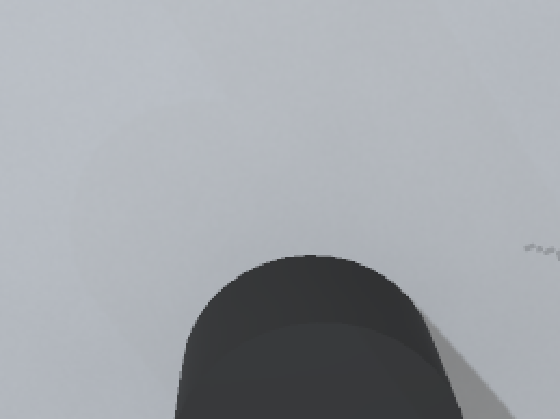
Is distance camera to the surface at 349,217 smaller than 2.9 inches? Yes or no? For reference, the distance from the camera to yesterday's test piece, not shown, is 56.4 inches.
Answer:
no
